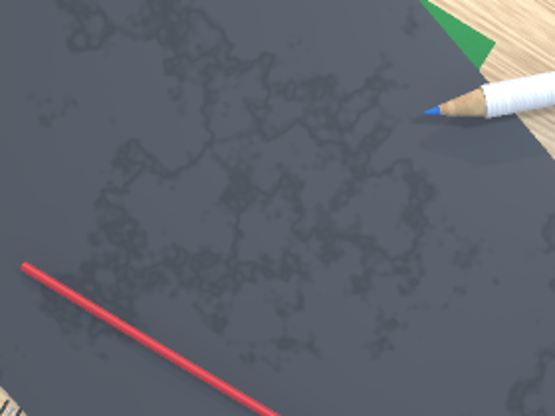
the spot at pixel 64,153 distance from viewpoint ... 30 centimetres
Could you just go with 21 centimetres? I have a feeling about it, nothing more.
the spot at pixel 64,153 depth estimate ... 30 centimetres
